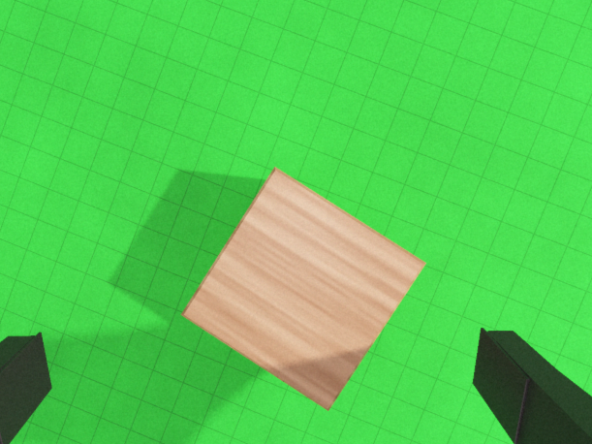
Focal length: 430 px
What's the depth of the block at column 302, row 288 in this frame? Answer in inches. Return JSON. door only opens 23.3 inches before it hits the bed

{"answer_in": 4.2}

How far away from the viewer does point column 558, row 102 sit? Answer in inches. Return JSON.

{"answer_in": 5.9}

